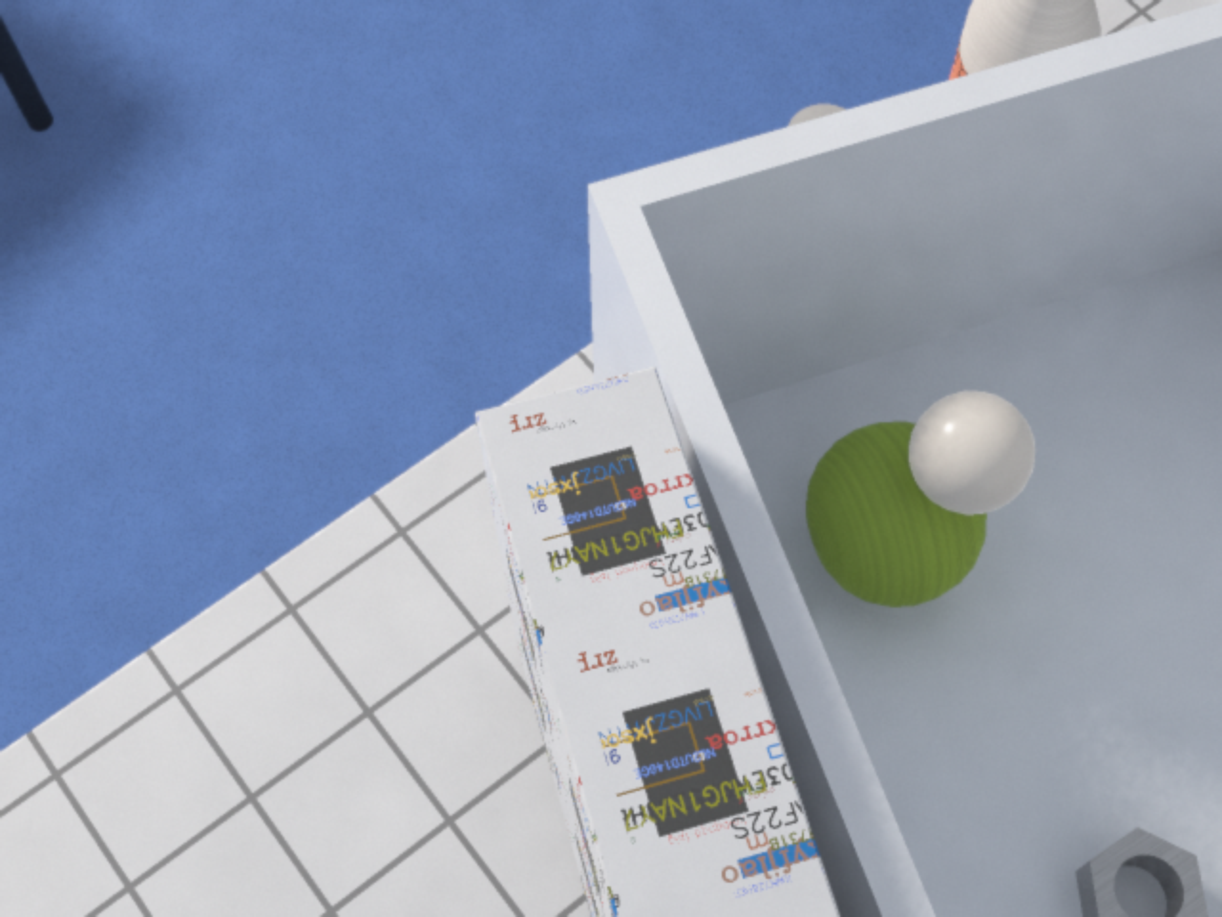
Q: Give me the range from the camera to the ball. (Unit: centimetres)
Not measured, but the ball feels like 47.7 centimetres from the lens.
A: ~55.3 cm
